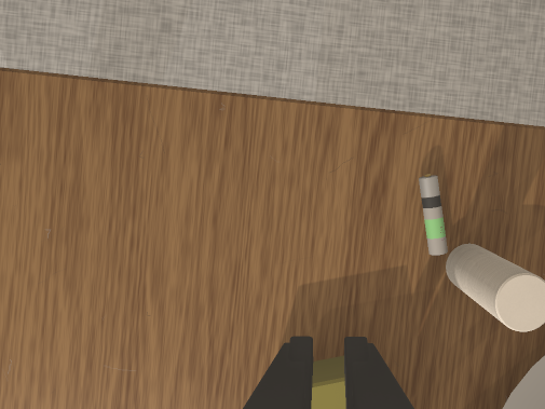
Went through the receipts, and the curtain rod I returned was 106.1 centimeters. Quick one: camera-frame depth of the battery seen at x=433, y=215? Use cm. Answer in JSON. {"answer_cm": 31.9}
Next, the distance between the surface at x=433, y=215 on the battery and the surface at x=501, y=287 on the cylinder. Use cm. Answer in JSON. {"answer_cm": 7.3}
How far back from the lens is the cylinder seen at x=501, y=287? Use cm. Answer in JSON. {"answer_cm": 25.4}
